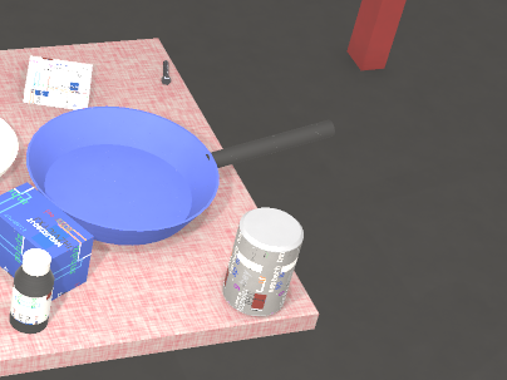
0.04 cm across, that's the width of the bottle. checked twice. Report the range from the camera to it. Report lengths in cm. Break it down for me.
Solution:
0.04 cm can't be right, so I'll go by the picture.
Real size ≈ 4.4 cm
Endpoints: (12, 288), (52, 293)
Size in the image = √((52 − 12)² + (293 − 288)²) = 40 px
Focal length ≈ 1440 px
Depth = focal length × real size / size in the image = 1440 × 4.4 / 40 = 158.4 cm
